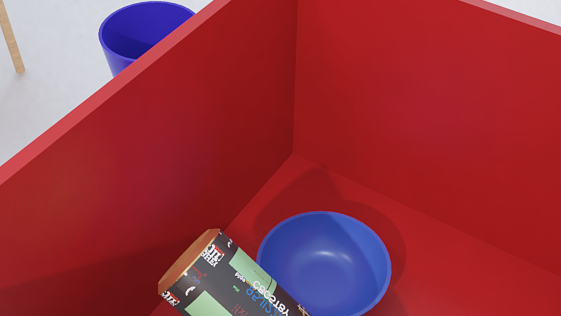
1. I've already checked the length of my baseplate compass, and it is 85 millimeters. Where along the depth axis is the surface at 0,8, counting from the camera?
around 1953 millimeters
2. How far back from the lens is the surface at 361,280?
around 556 millimeters
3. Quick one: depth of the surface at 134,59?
around 584 millimeters
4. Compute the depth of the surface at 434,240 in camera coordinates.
around 593 millimeters
